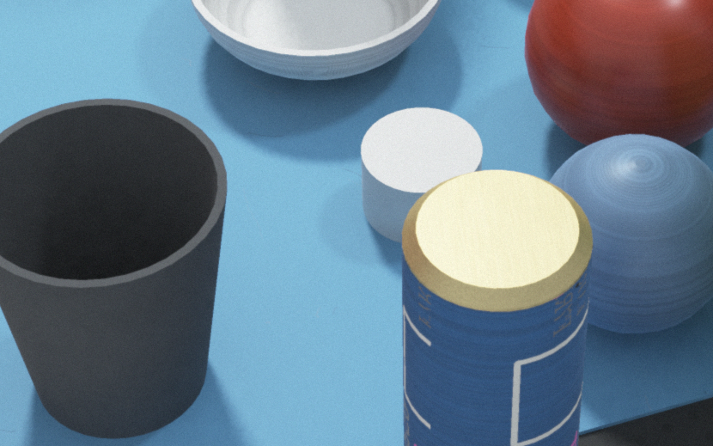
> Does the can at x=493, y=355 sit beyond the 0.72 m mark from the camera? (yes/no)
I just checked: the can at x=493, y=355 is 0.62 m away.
No.
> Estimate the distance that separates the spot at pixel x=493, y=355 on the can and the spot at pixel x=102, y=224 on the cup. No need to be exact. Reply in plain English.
Straight line: 0.18 m.
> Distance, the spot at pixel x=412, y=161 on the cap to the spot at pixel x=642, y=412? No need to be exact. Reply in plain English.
Straight line: 0.12 m.
